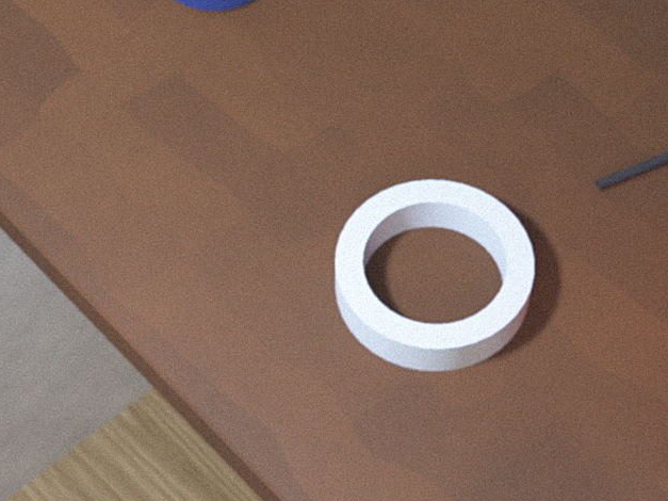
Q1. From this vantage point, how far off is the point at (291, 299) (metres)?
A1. 0.916

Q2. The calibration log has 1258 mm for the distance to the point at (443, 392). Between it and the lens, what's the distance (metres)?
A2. 1.258

